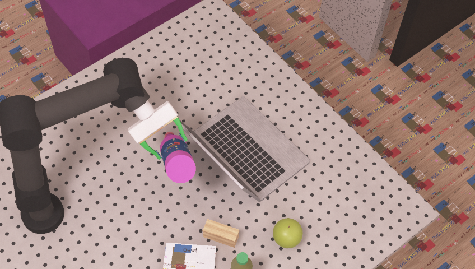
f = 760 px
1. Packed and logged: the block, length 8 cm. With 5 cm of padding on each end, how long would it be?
18 cm
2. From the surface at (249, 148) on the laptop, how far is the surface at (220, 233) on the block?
25 cm
